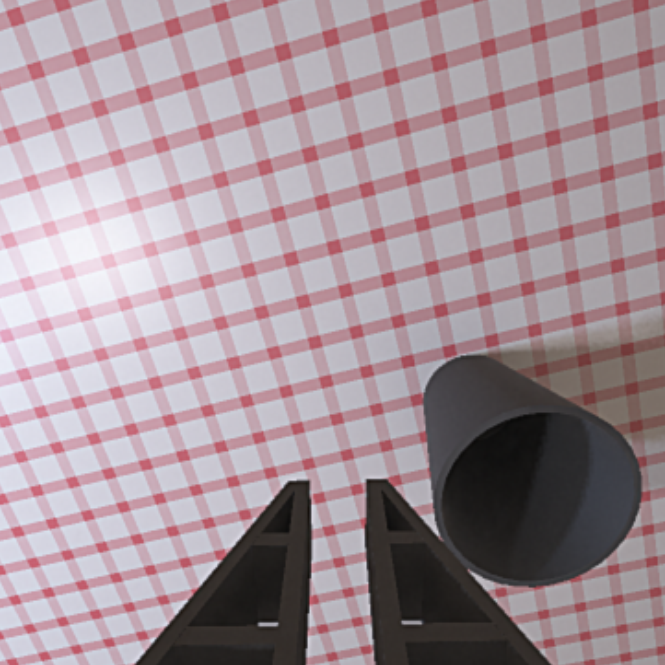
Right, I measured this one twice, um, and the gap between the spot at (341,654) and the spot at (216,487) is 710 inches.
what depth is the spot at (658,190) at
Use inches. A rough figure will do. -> The depth is 10 inches.
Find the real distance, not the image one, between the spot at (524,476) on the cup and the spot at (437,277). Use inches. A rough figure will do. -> It comes to 4 inches.
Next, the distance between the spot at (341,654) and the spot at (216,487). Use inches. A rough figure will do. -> That 710 inches doesn't fit this picture. I'd estimate 6 inches.
